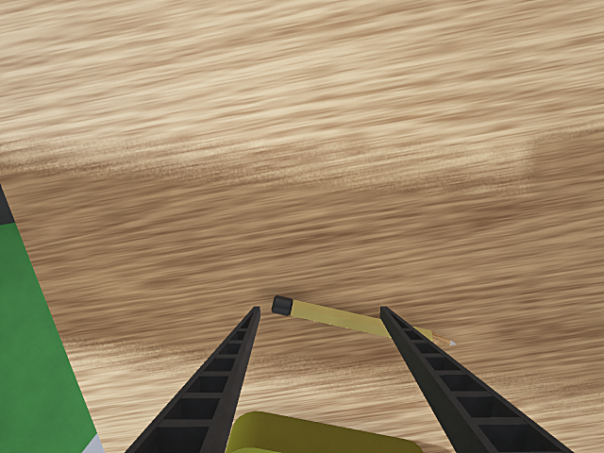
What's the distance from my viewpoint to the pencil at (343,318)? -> approximately 135mm
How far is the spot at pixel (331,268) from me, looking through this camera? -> approximately 139mm
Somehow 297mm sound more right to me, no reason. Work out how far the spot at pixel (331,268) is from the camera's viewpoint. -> approximately 139mm
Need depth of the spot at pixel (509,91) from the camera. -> approximately 122mm
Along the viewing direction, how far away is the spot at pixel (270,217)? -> approximately 134mm
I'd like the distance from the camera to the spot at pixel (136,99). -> approximately 123mm
